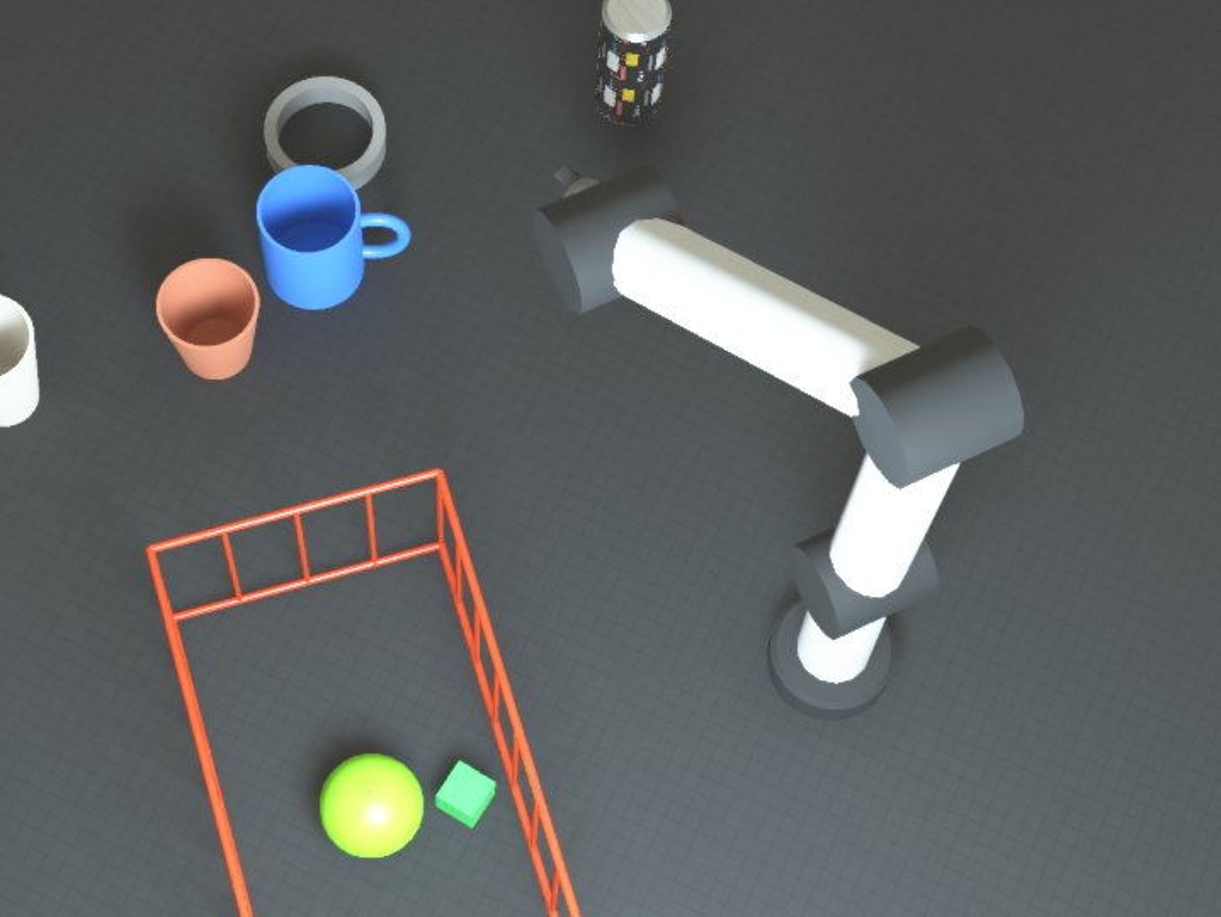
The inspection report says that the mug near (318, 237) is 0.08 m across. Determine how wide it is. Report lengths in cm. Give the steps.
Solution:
Actual size ≈ 8.0 cm (your figure)
No estimate is needed, so the answer is 8.0 cm.
